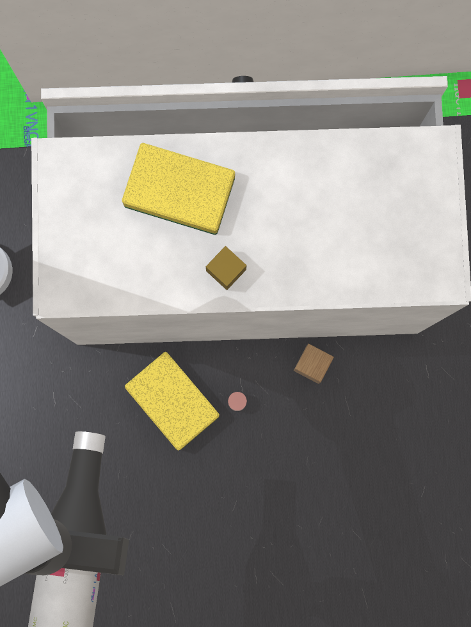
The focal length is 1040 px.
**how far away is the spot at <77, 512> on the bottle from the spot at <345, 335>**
53.4 cm

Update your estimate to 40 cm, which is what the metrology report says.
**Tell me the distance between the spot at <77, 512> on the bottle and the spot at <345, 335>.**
40 cm

